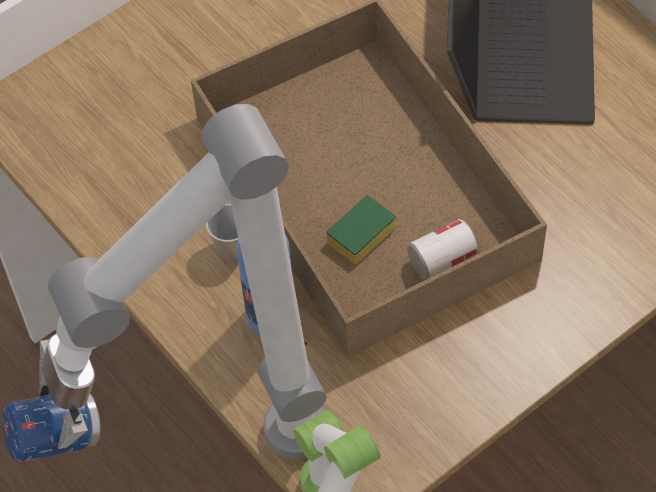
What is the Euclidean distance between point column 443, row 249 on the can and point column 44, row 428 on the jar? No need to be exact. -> About 0.9 meters
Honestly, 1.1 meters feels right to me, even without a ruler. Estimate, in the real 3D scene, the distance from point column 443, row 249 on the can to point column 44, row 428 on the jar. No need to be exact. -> About 0.9 meters
